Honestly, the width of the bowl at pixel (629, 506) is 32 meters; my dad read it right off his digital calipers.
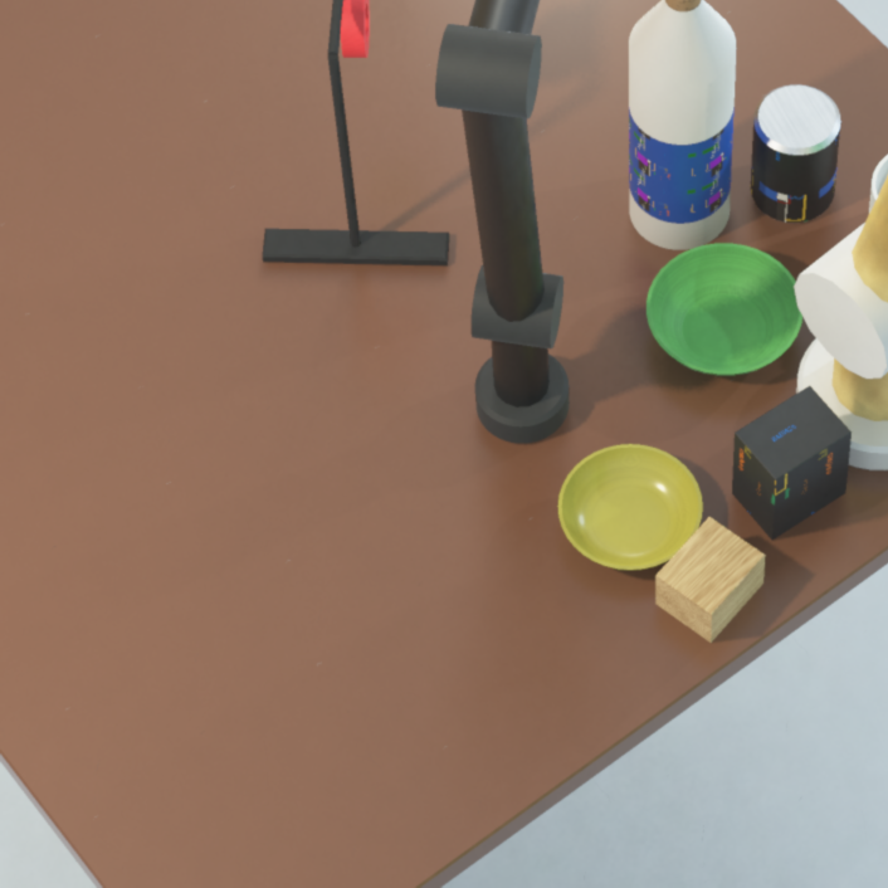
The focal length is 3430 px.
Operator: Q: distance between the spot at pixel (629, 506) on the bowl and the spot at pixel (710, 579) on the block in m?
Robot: 0.12 meters.
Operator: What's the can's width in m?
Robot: 0.07 meters.
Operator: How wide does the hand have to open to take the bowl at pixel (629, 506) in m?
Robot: I think there's been a mix-up: it looks like 0.11 meters, not 32 meters.
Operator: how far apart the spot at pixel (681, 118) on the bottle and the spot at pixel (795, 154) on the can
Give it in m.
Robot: 0.13 meters.
